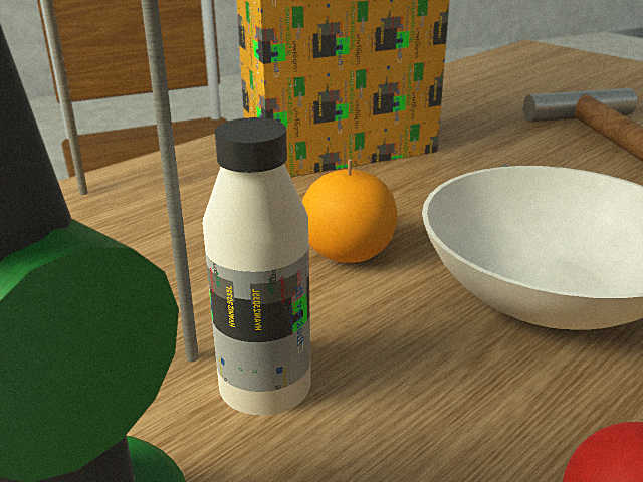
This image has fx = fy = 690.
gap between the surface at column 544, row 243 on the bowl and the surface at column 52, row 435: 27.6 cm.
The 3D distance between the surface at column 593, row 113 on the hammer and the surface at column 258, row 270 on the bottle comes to 36.7 cm.
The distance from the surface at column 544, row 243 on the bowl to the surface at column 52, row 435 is 27.6 cm.
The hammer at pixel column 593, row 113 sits 50.4 cm from the camera.
